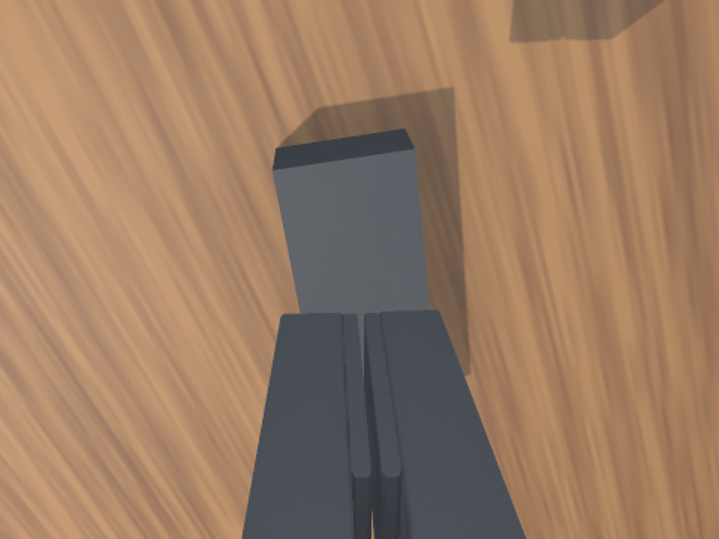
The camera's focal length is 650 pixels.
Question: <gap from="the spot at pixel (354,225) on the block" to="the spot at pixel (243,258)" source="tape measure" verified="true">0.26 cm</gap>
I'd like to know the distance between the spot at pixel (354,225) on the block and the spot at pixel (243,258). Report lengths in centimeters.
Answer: About 4.2 cm, going by the photo. Is 0.26 cm a typo?

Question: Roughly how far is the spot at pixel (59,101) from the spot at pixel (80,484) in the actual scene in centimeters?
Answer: 13.6 cm

